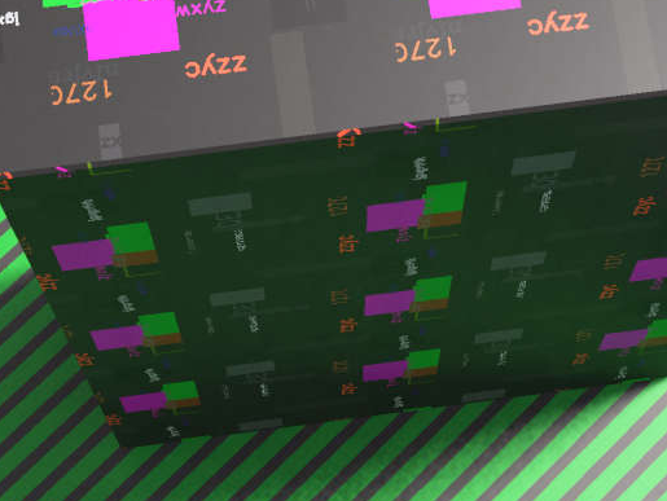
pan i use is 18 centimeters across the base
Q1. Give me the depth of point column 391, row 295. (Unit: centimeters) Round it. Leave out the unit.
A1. 46

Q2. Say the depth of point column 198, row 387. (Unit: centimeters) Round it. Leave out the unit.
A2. 52

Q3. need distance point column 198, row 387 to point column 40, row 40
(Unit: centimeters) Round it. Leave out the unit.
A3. 17

